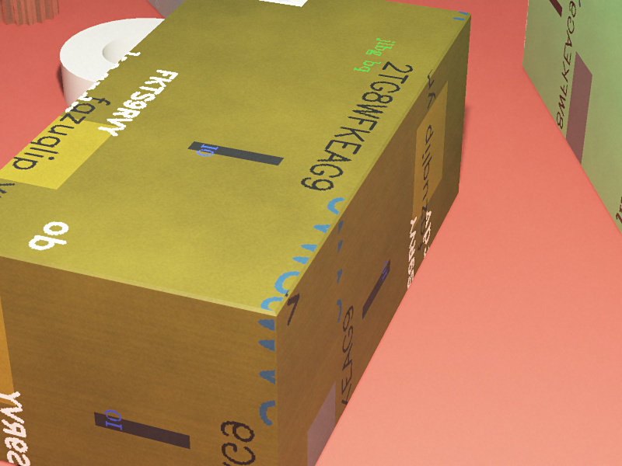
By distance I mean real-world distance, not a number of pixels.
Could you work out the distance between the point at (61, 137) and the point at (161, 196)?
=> 4.7 cm
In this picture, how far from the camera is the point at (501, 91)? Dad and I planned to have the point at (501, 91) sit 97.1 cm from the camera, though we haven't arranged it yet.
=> 61.2 cm
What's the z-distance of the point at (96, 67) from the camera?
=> 58.7 cm
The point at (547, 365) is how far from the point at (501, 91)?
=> 19.4 cm
